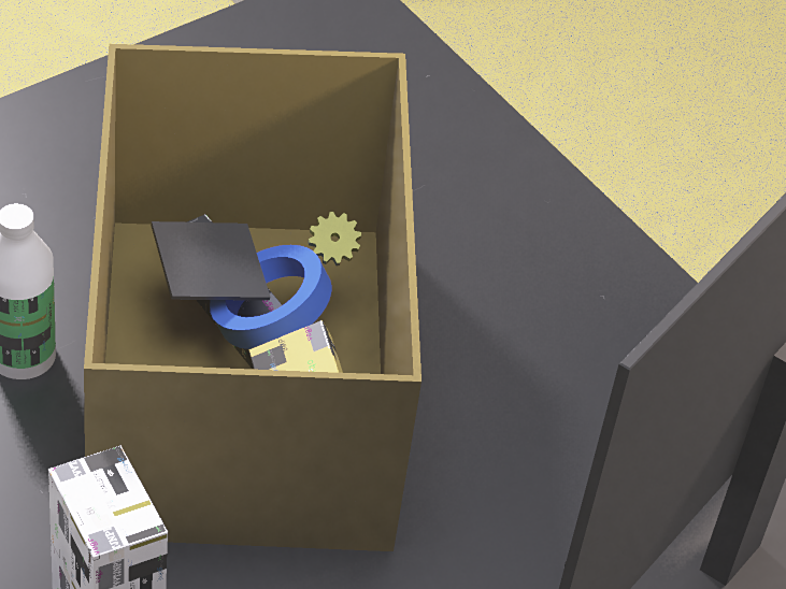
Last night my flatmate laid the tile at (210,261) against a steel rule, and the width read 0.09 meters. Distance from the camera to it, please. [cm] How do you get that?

Real size ≈ 9.0 cm (your figure)
Edge pixels: (160, 260), (258, 261)
Size in the image = √((258 - 160)² + (261 - 260)²) = 98 px
Focal length ≈ 2240 px
Distance from the camera = focal length · real size / size in the image = 2240 · 9.0 / 98 = 205.7 cm
